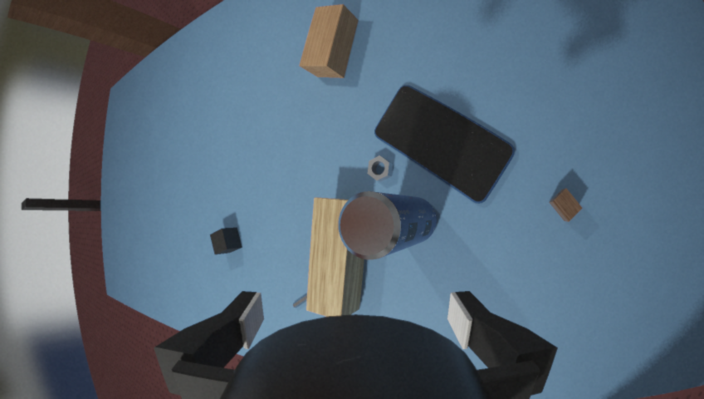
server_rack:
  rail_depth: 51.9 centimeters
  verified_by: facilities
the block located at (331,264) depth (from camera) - 35.3 centimeters
